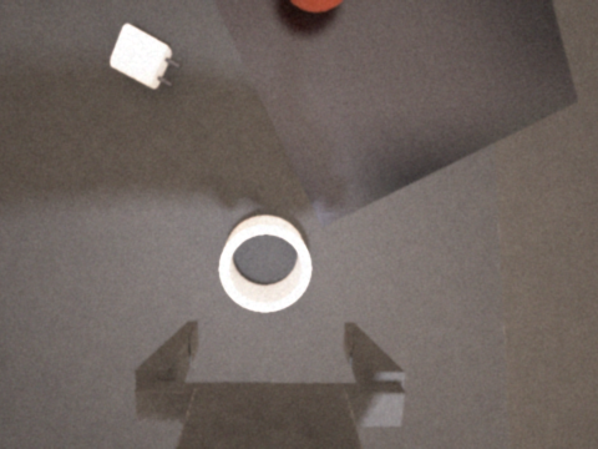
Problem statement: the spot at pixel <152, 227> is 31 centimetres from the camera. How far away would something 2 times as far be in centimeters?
That would be 62 centimetres.
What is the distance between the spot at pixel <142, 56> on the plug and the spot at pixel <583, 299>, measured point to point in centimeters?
It comes to 152.1 centimetres.
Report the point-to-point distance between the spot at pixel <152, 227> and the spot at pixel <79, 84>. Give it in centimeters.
13.7 centimetres
